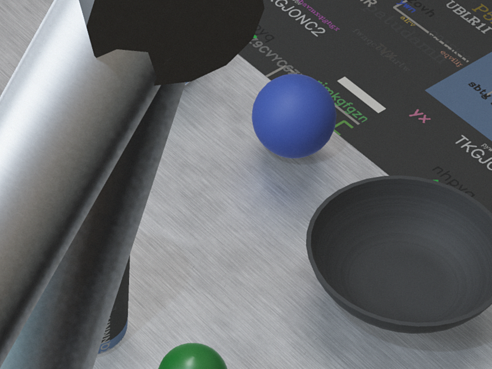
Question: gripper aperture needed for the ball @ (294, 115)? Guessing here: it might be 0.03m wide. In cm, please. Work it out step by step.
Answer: Distance from the camera ~ 131.6 cm
Edge pixels: (264, 145), (323, 86)
Size in pixels = sqrt((323 - 264)**2 + (145 - 86)**2) = 83 px
Focal length ~ 1980 px
Actual size = distance from the camera * size in pixels / focal length = 131.6 * 83 / 1980 = 5.5 cm
